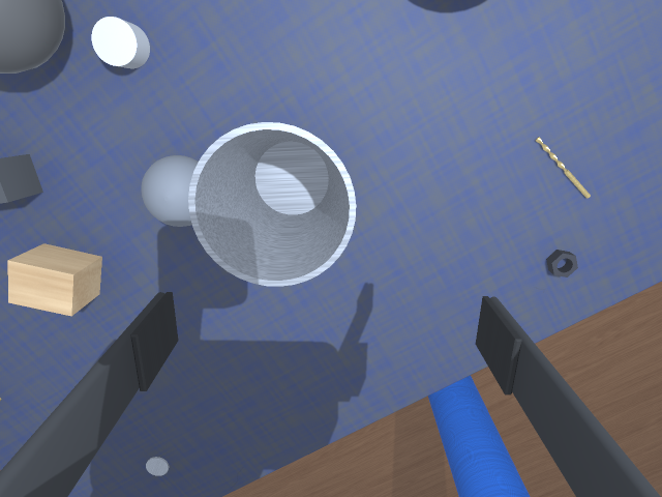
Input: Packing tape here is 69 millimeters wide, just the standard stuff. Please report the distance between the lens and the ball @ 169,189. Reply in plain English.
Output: It's roughly 235 millimeters from the lens.
